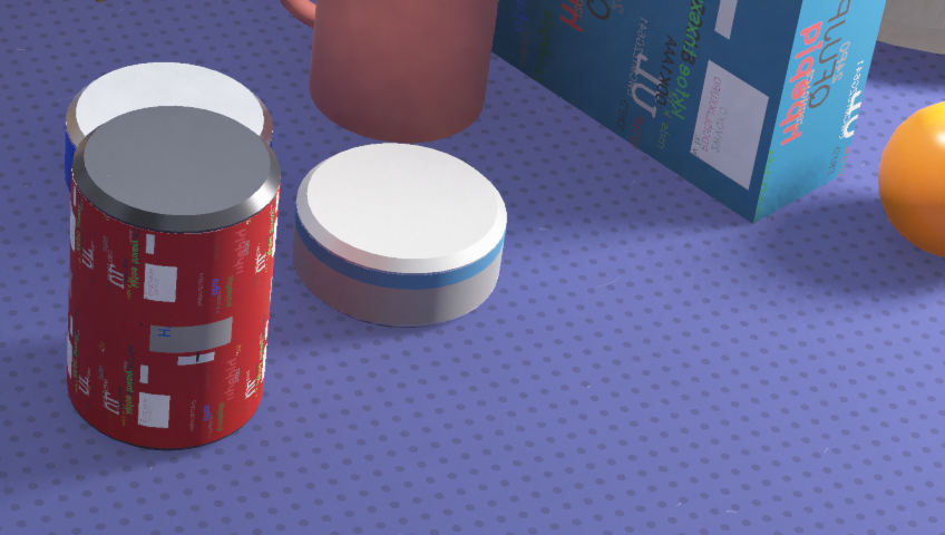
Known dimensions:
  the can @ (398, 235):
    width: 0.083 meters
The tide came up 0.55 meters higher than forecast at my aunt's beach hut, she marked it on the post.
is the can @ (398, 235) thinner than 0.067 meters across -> No.
